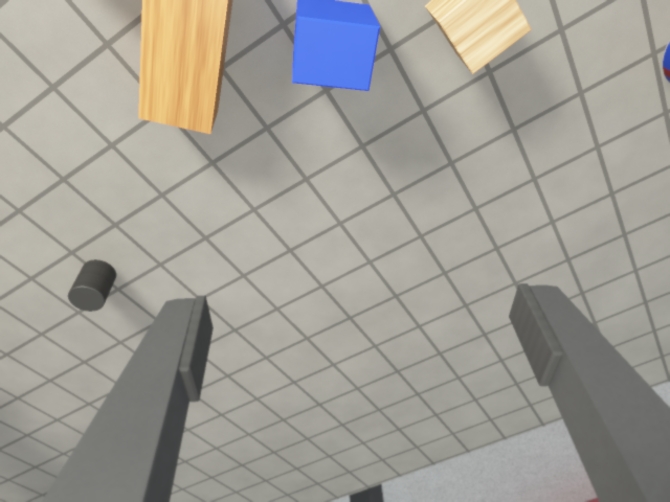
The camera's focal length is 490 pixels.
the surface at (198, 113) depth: 298 millimetres
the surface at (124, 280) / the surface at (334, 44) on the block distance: 275 millimetres
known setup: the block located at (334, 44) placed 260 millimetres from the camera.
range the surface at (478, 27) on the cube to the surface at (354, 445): 487 millimetres
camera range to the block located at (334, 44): 260 millimetres
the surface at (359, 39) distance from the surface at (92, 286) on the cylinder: 271 millimetres
